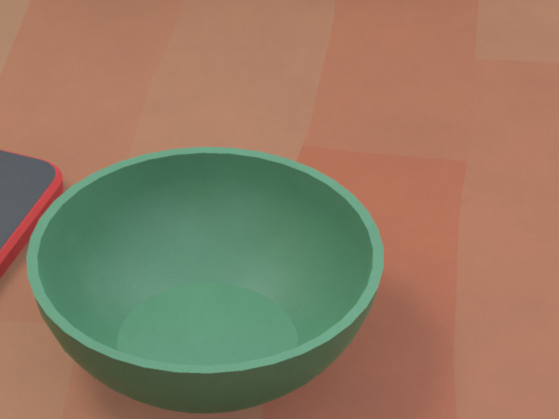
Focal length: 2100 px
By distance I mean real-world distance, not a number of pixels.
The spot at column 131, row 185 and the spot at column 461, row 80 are 15 cm apart.
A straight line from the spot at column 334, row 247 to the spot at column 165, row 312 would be 5 cm long.
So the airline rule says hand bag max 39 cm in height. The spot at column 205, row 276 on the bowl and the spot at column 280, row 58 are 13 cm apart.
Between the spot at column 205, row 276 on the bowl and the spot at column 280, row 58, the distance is 13 cm.
